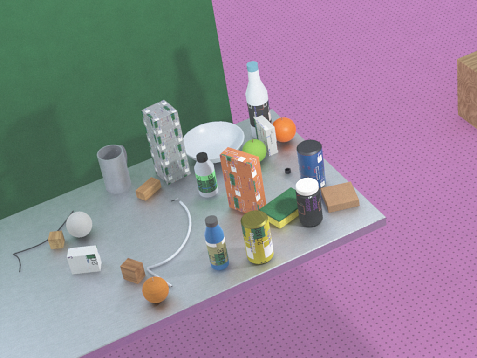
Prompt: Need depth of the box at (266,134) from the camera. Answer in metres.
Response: Roughly 2.87 m from the viewpoint.

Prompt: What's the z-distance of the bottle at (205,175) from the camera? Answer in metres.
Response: Roughly 2.77 m from the viewpoint.

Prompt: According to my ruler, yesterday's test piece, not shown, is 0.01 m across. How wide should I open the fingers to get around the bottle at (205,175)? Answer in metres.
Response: Roughly 0.05 m.

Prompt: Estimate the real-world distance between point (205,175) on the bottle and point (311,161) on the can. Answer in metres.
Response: Roughly 0.28 m.

